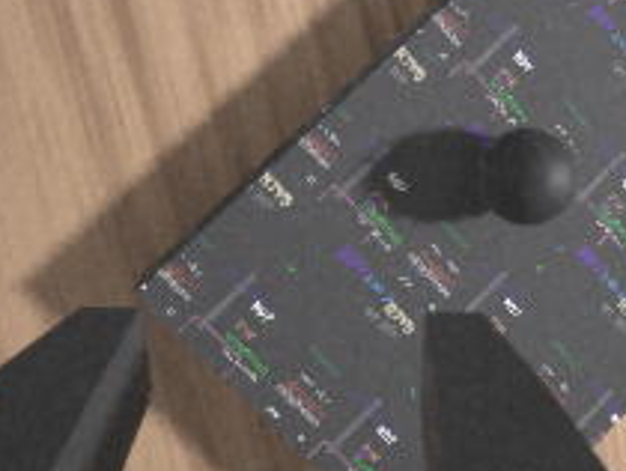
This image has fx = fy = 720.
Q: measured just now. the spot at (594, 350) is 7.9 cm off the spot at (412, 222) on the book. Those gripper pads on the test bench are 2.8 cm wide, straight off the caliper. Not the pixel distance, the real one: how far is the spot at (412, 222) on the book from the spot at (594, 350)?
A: 7.9 cm
